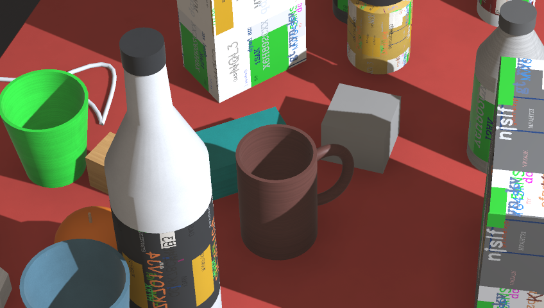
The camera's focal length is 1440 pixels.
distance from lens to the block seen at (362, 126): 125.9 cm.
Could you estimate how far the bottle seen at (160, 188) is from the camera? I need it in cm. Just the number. 101.3
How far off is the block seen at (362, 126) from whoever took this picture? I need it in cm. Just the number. 125.9
